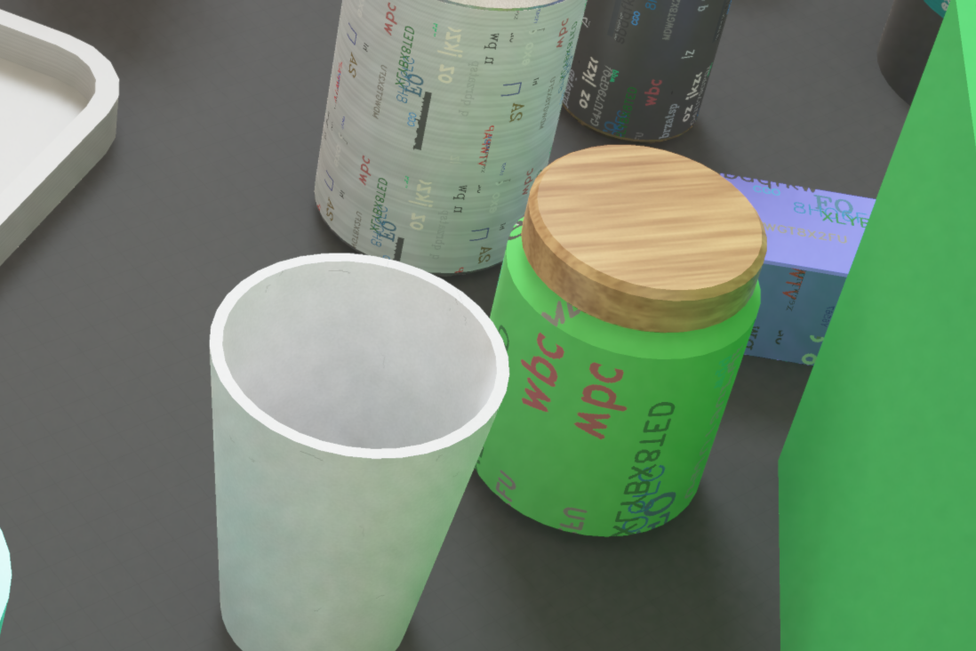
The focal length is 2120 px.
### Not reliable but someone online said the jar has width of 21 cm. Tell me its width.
6.9 cm

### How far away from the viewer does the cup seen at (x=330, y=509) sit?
50.1 cm

